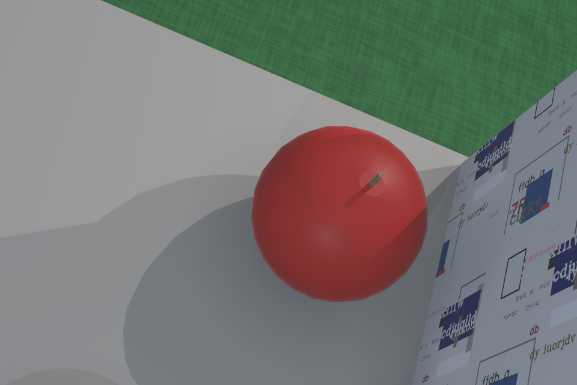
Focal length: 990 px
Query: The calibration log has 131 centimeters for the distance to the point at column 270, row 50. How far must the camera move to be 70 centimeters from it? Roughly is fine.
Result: That comes to 61 centimeters.
